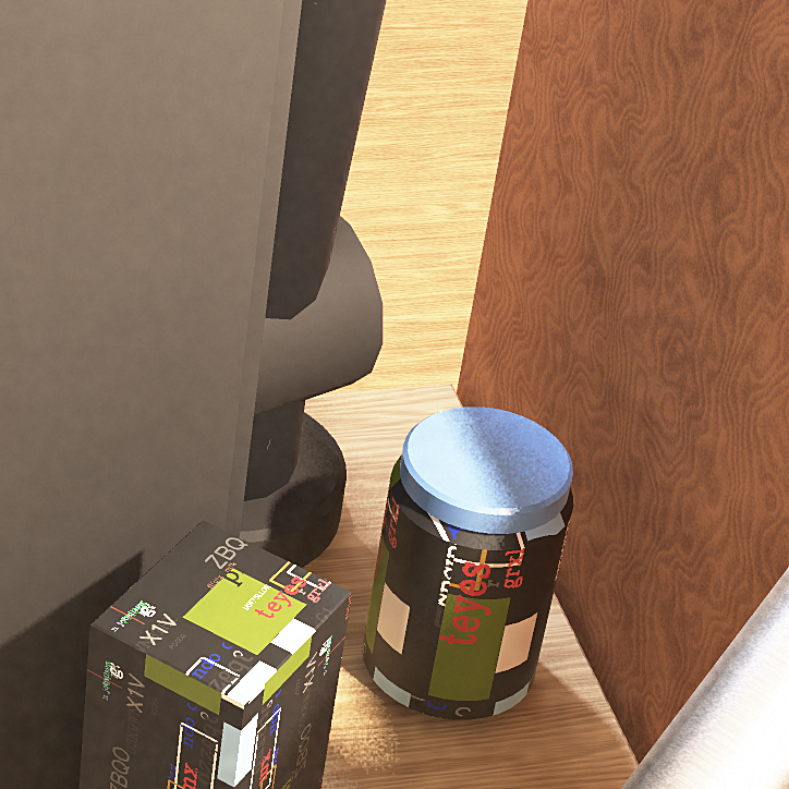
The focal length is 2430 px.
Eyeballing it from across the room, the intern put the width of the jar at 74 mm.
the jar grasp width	82 mm
